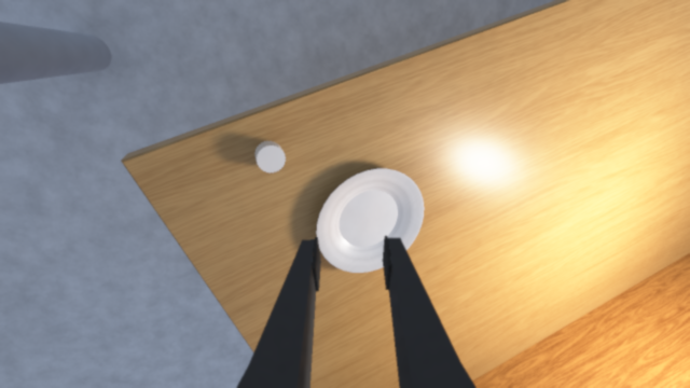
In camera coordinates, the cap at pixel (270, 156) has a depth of 34.1 centimeters.
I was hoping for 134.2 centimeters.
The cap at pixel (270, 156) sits 34.1 centimeters from the camera.
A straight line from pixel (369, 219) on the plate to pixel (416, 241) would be 10.4 centimeters long.
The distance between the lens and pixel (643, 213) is 68.7 centimeters.
